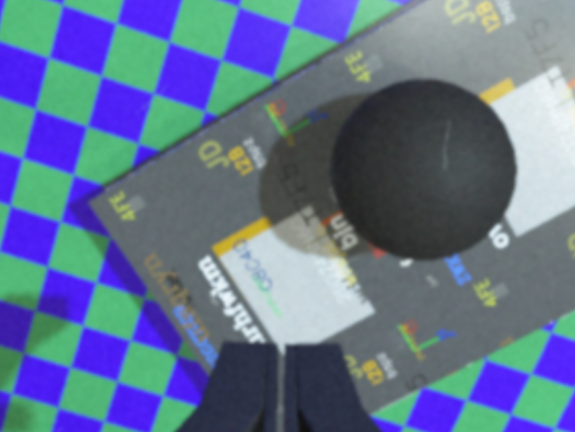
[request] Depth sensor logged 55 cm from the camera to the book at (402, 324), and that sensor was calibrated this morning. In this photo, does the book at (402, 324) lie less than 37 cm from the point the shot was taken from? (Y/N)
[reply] N
